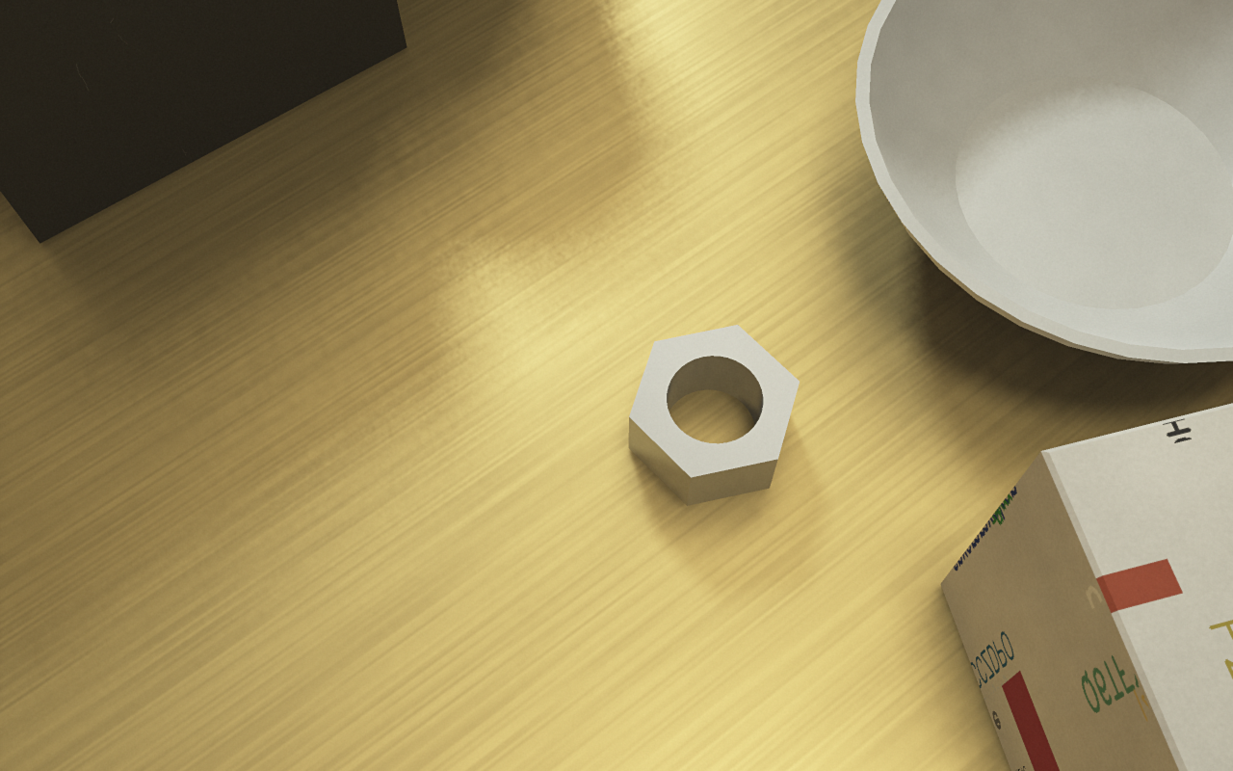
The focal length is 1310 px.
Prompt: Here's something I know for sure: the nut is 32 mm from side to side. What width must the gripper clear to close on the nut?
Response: 32 mm

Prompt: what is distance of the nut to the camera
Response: approximately 288 mm

